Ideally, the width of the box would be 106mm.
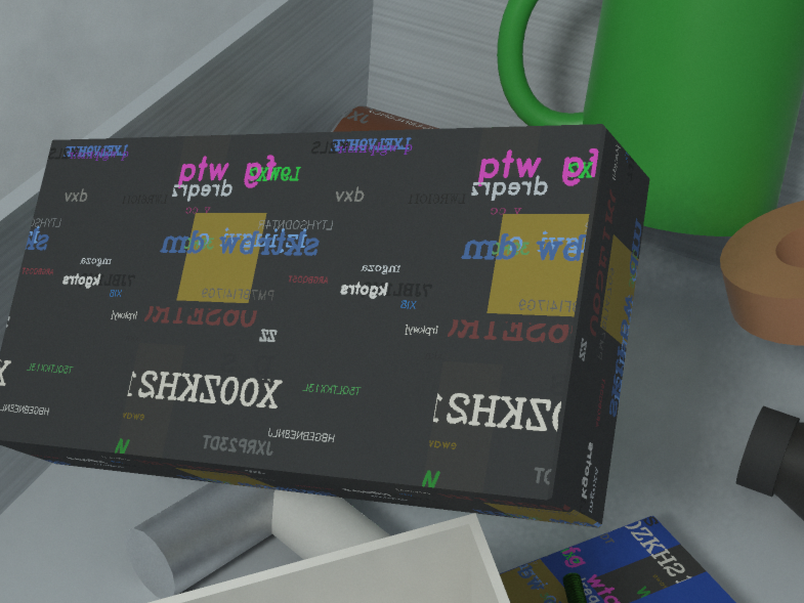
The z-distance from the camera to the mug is 540mm.
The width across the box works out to 96mm.
